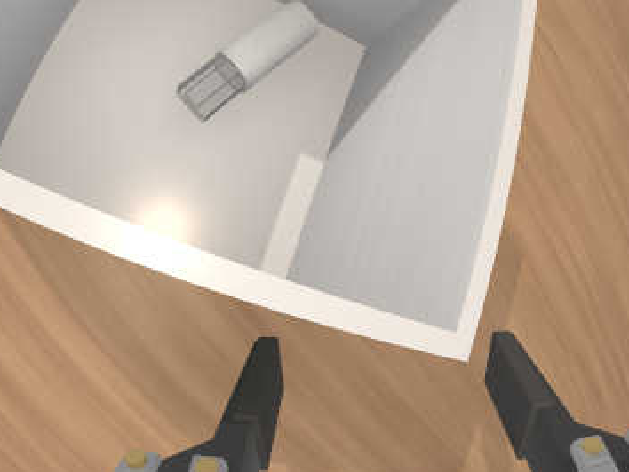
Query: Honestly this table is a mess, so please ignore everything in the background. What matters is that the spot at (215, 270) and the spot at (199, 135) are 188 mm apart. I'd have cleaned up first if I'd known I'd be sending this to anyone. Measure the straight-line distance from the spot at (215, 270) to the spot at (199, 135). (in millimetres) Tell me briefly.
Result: Straight line: 188 mm.
